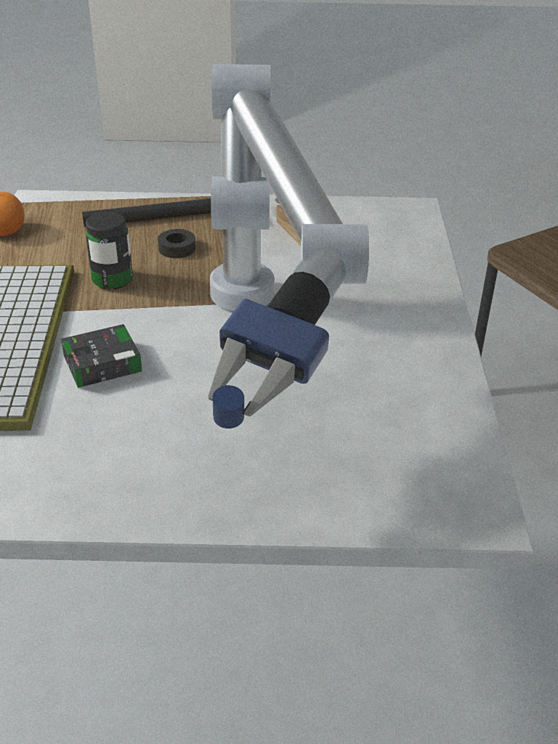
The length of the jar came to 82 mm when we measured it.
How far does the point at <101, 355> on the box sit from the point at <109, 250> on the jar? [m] From the point at <109, 250> on the jar to the point at <101, 355> on the box it is 0.146 meters.
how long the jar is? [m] Along its longest axis, the jar measures 0.082 meters.
